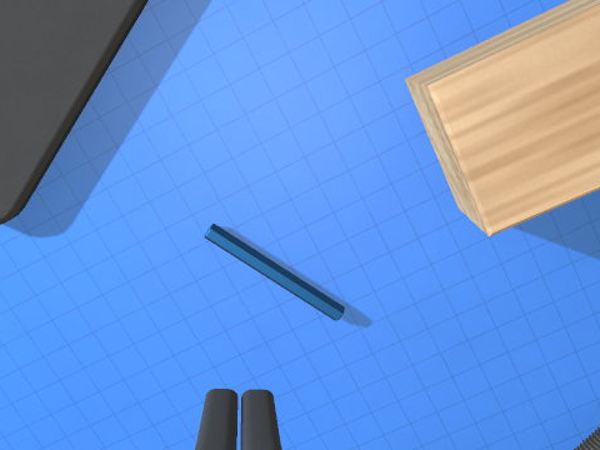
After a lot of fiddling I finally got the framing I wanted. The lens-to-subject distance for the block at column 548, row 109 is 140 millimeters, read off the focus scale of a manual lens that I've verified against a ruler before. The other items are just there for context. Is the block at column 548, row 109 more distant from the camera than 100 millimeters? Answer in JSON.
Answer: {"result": true}
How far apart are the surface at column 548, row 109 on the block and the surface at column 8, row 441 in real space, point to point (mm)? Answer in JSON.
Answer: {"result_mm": 174}
